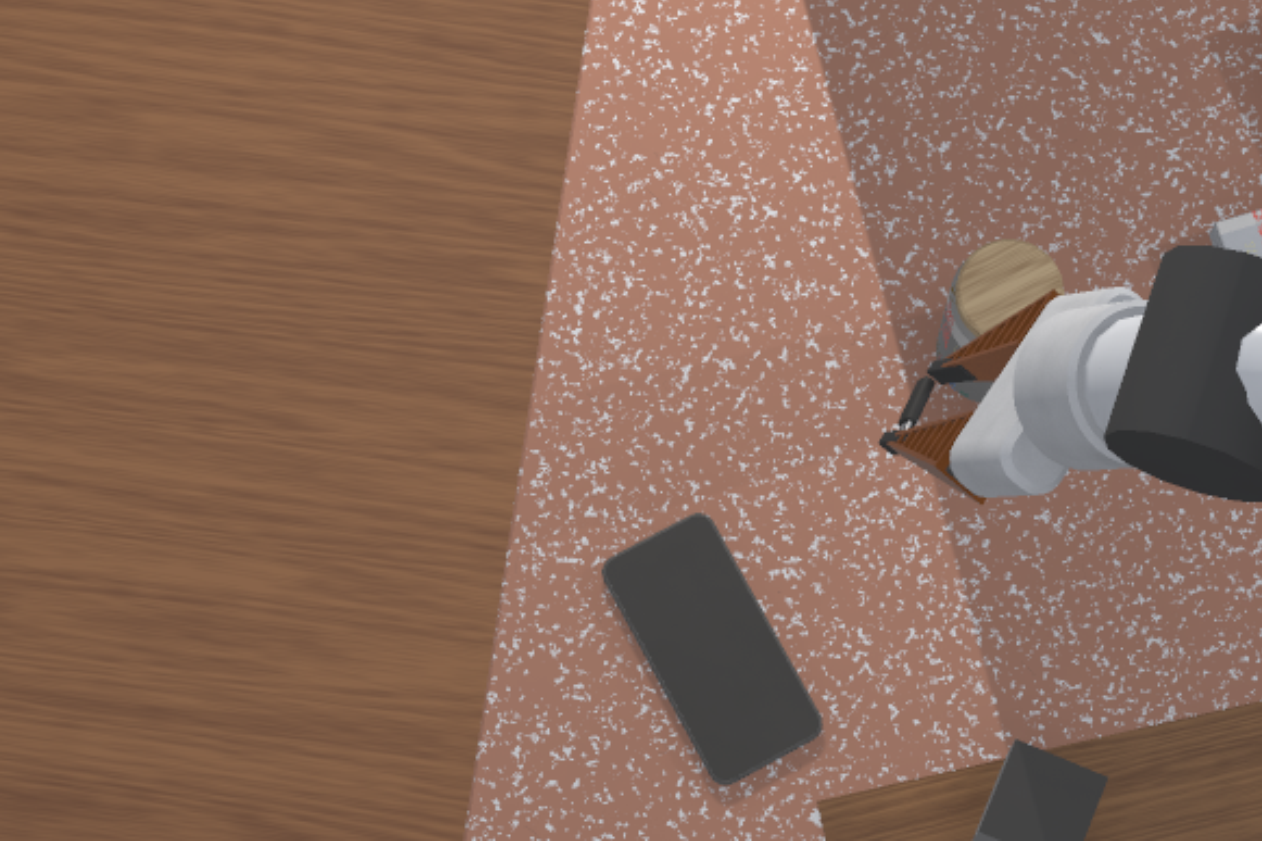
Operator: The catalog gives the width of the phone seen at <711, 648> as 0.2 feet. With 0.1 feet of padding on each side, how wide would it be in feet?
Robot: That would be 0.4 feet.
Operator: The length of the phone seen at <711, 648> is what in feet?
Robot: 0.4 feet end to end.
